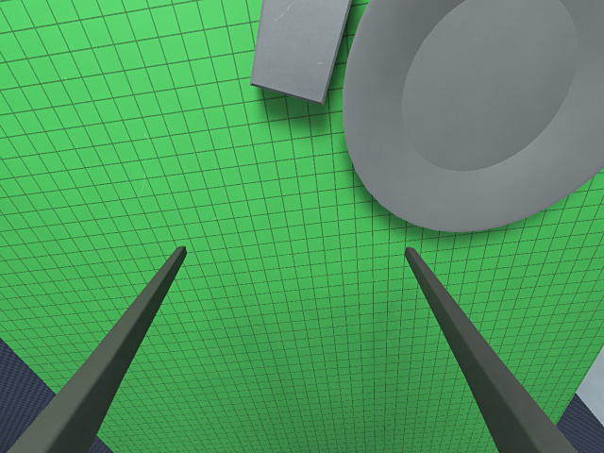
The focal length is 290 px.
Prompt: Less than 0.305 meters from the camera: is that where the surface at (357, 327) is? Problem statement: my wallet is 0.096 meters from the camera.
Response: yes

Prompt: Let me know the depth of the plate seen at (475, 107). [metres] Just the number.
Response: 0.162

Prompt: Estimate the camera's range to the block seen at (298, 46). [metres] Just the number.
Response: 0.131

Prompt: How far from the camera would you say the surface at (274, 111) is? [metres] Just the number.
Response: 0.166

